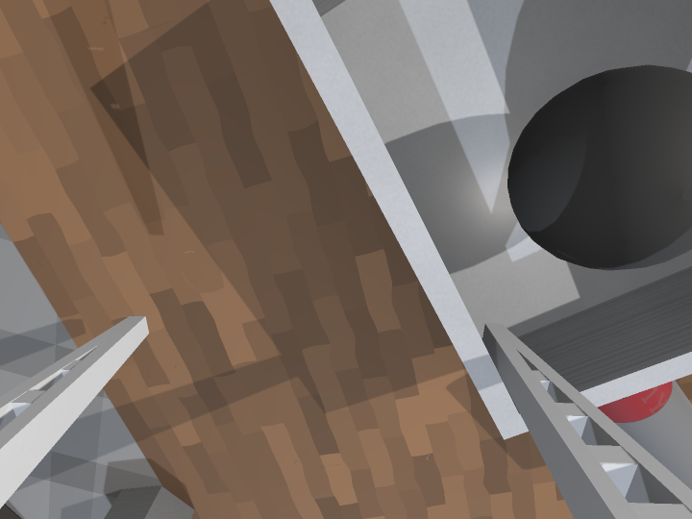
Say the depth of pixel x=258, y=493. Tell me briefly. It's about 16.2 centimeters away.
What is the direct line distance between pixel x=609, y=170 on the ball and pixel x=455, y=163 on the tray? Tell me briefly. 4.3 centimeters
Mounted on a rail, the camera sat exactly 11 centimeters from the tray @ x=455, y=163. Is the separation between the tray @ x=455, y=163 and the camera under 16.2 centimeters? Yes
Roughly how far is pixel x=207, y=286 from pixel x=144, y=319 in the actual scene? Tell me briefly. Straight line: 2.4 centimeters.
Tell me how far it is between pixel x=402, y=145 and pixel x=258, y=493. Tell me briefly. Straight line: 15.8 centimeters.
